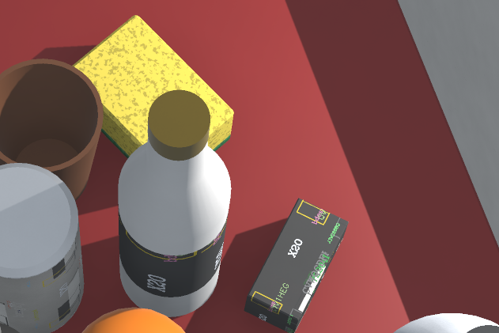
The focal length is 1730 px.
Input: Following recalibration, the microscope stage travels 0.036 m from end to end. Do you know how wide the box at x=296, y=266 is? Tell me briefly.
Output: The box at x=296, y=266 measures 0.034 m across.
